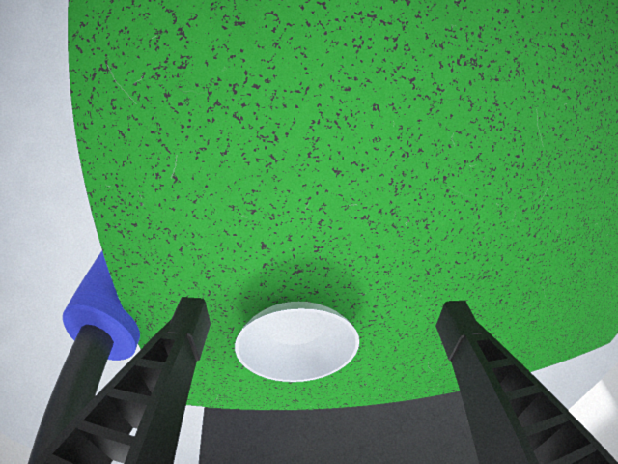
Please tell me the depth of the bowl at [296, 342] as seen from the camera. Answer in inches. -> About 12.2 inches.
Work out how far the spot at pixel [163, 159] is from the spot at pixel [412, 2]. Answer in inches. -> About 7.7 inches.
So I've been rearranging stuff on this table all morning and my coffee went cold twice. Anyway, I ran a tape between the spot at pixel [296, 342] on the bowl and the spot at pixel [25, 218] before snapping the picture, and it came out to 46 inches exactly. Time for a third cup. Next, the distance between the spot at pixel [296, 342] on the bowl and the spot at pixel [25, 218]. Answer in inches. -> 46 inches.
